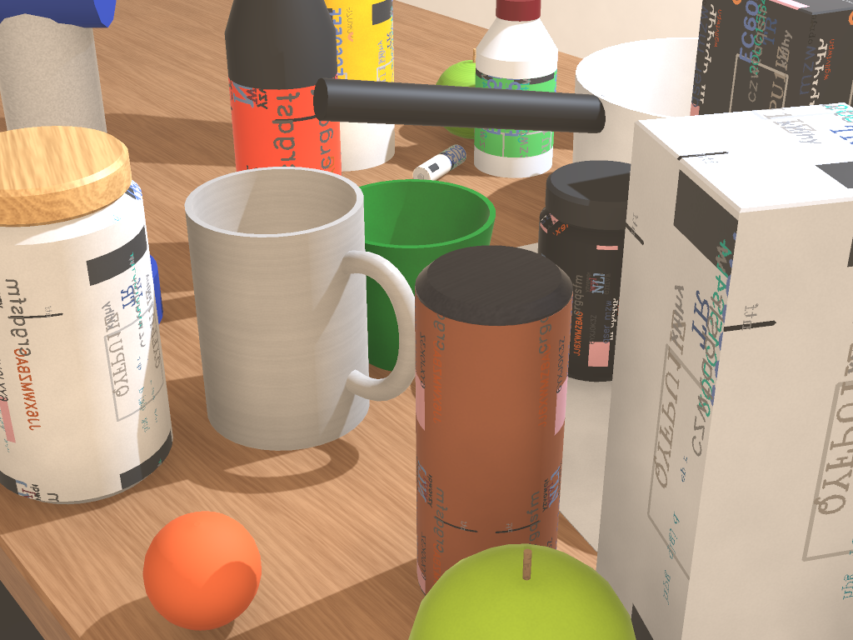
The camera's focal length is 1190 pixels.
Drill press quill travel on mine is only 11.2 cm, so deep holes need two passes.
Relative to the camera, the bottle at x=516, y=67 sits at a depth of 78.6 cm.
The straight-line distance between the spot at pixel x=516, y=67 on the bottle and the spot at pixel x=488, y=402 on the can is 44.1 cm.
